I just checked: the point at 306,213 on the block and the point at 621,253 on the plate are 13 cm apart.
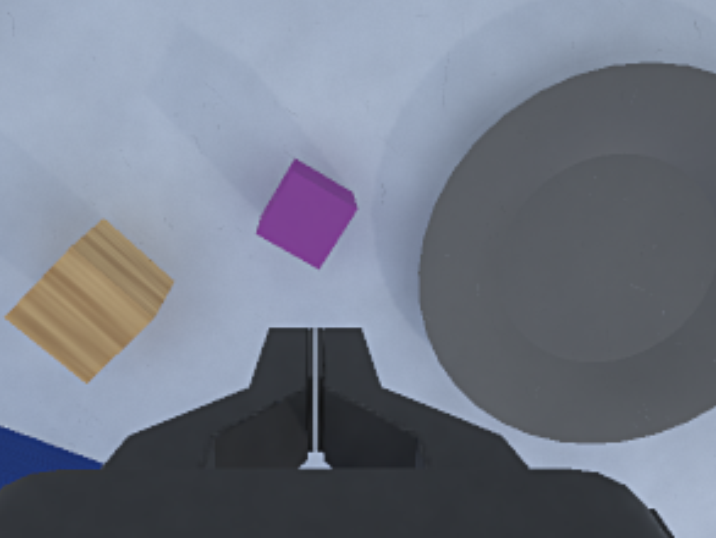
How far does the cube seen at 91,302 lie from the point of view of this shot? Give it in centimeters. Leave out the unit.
22.6
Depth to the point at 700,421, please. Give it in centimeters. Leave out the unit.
30.4
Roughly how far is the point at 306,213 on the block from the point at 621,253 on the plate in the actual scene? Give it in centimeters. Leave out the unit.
13
